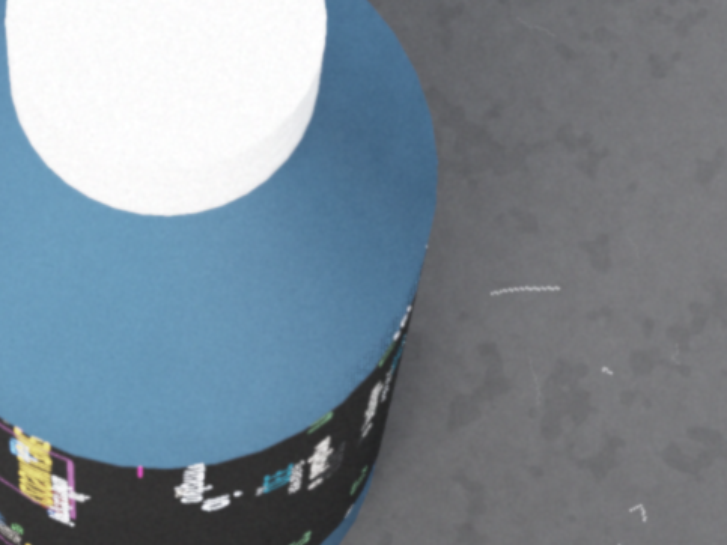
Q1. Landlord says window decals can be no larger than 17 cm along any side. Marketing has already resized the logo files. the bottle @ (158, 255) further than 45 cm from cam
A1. Nope

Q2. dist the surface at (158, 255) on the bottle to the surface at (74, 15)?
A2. 2.8 cm

